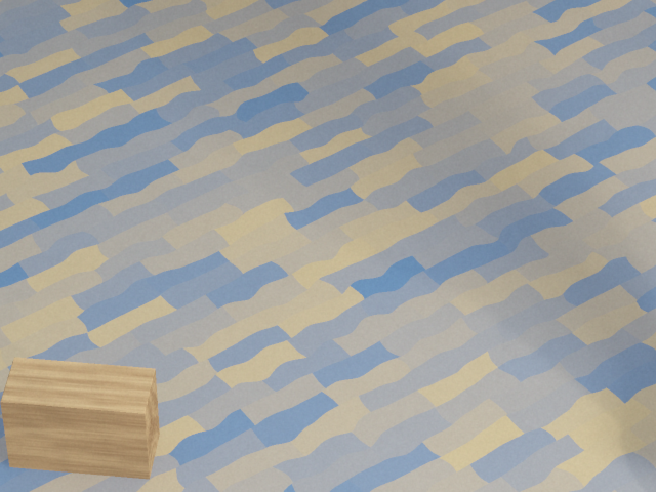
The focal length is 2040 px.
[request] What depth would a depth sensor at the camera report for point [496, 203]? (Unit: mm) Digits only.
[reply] 1356
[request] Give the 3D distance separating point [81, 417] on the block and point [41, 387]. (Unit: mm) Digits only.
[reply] 29
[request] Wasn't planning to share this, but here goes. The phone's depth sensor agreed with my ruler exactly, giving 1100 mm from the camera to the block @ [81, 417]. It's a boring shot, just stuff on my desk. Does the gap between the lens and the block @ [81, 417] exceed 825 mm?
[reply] Yes.
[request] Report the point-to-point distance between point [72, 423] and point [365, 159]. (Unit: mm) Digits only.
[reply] 322
